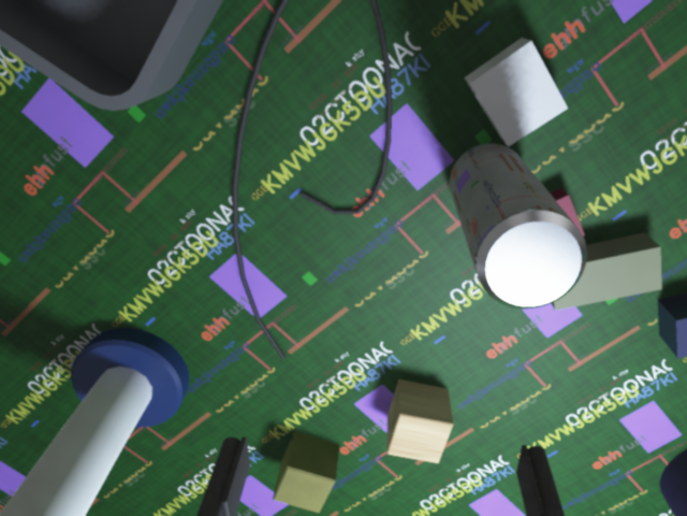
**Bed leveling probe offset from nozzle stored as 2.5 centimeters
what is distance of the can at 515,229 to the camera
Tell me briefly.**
Estimated at 24.1 centimeters.

